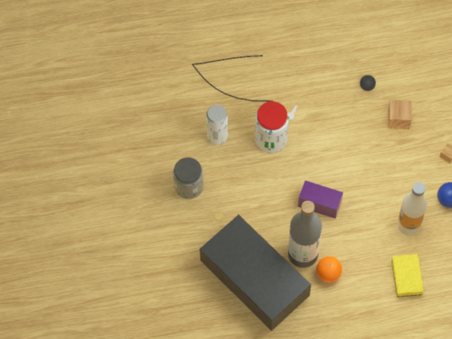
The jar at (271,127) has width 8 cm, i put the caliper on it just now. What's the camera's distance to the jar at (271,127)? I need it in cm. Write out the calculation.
Real span ≈ 8.0 cm (as stated)
Endpoints: (255, 127), (287, 127)
Apparent span = 287 − 255 = 32 px
Focal length ≈ 1460 px
Distance from the camera = focal length × real span / apparent span = 1460 × 8.0 / 32 = 365.0 cm
